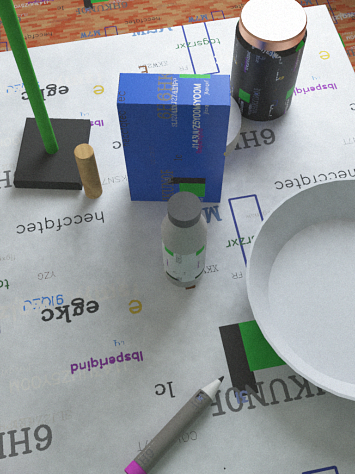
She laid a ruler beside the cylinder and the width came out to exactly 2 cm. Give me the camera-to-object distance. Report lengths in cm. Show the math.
Physical size = 2.0 cm, as given
Endpoints: (79, 173), (97, 168)
Size in the image = √((97 - 79)² + (173 - 168)²) = 19 px
Focal length ≈ 600 px
Distance = focal length × physical size / size in the image = 600 × 2.0 / 19 = 63.2 cm
